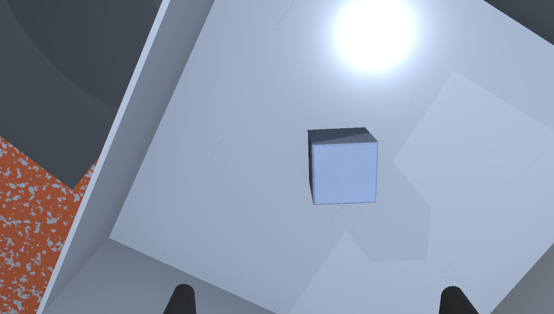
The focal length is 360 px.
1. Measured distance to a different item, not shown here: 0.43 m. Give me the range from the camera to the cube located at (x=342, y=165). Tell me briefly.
The cube located at (x=342, y=165) sits 0.212 m from the camera.
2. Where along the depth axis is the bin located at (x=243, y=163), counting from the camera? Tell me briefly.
The depth of the bin located at (x=243, y=163) is 0.253 m.
